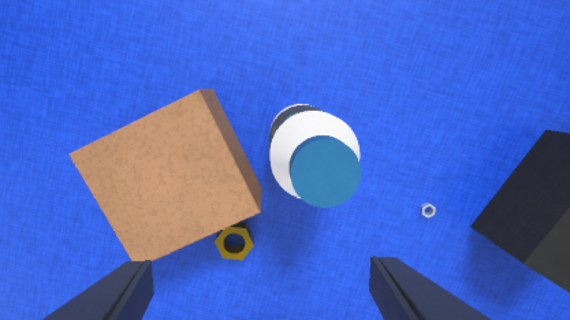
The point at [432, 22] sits 28 centimetres from the camera.
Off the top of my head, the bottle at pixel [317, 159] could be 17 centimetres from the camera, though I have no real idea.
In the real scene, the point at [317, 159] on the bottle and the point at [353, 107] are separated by 13 centimetres, point to point.
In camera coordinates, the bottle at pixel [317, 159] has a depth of 16 centimetres.
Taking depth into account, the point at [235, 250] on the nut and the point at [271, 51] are 15 centimetres apart.
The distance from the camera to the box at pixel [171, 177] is 23 centimetres.
